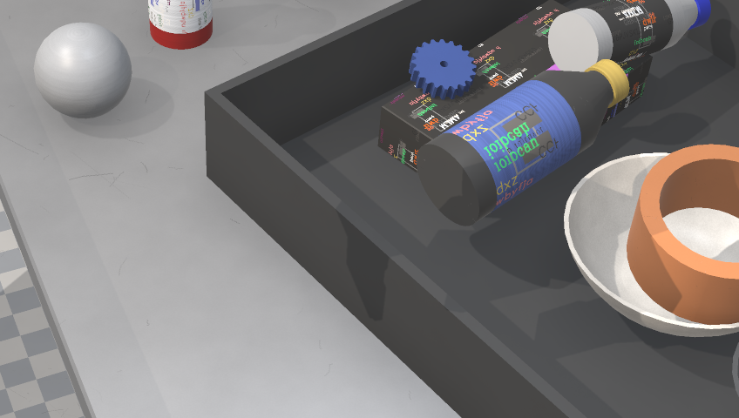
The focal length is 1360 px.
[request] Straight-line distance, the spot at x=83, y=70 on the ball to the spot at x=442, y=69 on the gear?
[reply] 0.244 m.
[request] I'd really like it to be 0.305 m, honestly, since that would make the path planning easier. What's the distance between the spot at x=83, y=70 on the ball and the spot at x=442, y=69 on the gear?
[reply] 0.244 m.
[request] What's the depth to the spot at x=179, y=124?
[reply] 0.96 m.
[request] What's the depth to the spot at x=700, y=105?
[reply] 1.008 m.
